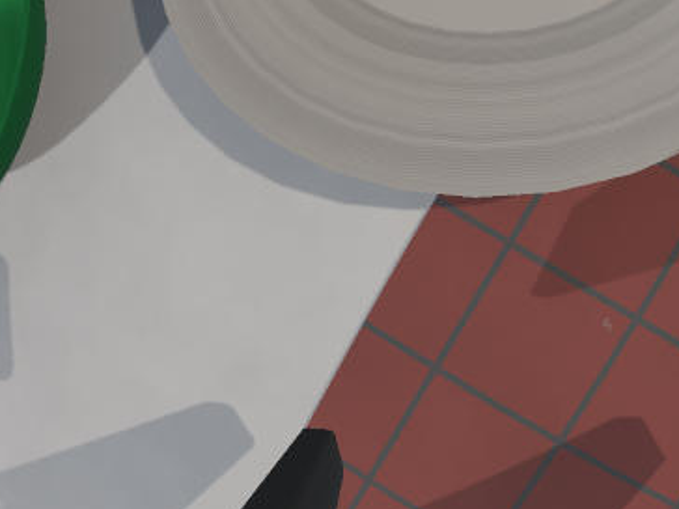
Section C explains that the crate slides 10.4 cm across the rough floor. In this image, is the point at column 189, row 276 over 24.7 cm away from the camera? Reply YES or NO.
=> NO
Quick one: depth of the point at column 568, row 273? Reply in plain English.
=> Roughly 15.6 cm from the viewpoint.
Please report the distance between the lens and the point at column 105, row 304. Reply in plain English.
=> It's roughly 20.8 cm from the lens.
